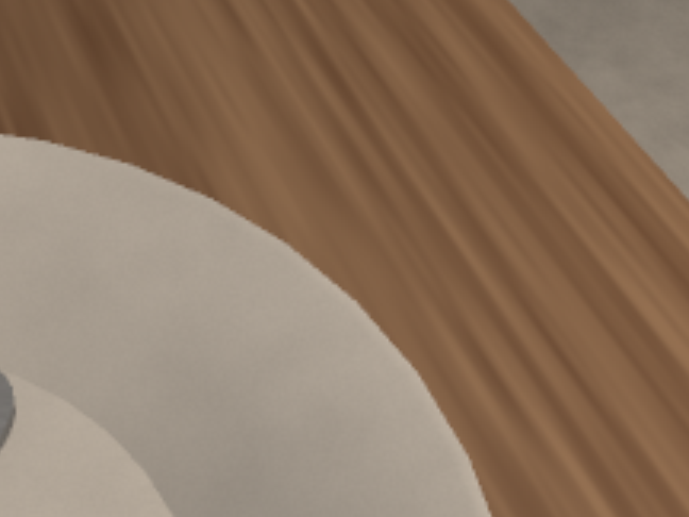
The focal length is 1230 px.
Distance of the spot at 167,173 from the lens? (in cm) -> 28
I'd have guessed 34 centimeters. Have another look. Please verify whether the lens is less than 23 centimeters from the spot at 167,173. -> No
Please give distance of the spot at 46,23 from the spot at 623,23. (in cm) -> 135
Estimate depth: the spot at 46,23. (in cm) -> 32
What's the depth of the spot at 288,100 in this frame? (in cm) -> 30
